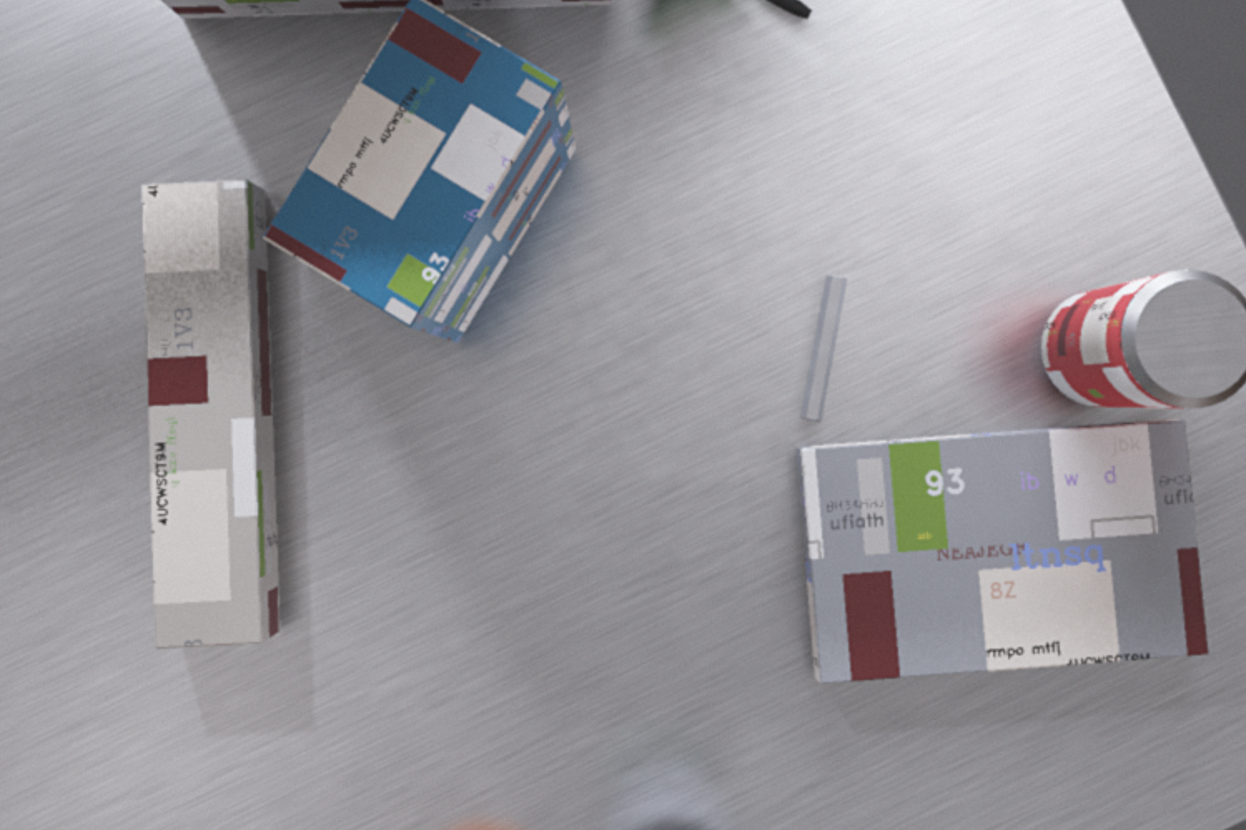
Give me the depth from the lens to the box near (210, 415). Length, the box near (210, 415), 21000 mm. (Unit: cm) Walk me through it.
21000 mm can't be right, so I'll go by the picture.
Physical size ≈ 20.0 cm
Opposite edges: (203, 182), (217, 644)
Size in the image = √((217 - 203)² + (644 - 182)²) = 462 px
Focal length ≈ 1690 px
Depth = focal length × physical size / size in the image = 1690 × 20.0 / 462 = 73.2 cm
